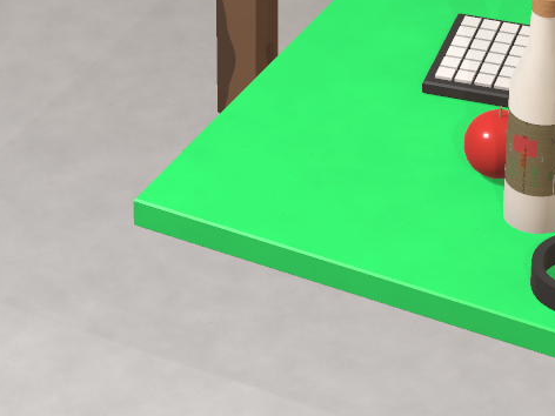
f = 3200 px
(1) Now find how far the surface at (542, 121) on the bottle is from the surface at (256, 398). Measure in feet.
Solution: 4.7
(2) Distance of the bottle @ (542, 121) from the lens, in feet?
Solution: 9
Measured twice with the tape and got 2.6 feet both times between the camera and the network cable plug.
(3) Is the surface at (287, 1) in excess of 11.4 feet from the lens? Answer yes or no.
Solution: Yes
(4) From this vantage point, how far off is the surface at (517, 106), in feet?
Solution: 9
